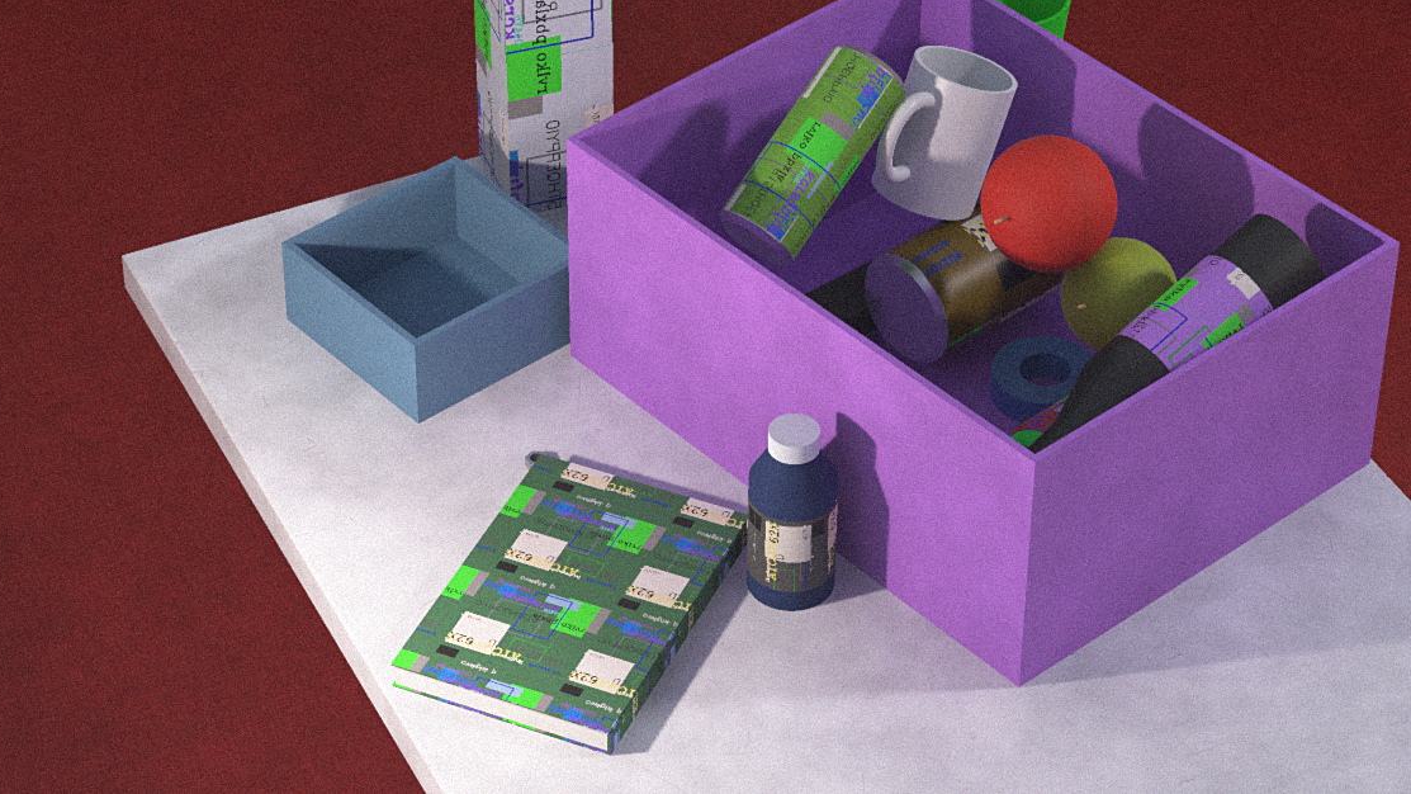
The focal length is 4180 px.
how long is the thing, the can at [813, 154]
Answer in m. About 0.14 metres.
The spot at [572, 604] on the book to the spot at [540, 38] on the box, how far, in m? About 0.42 metres.
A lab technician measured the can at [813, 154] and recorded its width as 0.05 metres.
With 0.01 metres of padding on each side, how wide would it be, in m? 0.07 metres.
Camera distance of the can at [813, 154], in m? About 2.45 metres.
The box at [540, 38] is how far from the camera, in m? About 2.6 metres.
